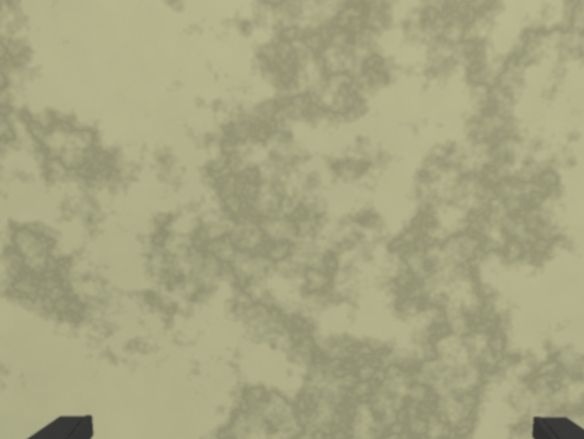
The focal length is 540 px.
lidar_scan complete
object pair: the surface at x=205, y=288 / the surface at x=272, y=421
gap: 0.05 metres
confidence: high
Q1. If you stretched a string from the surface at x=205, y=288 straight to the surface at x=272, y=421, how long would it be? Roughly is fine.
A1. 0.05 metres.

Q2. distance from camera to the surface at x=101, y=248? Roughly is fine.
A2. Approximately 0.17 metres.

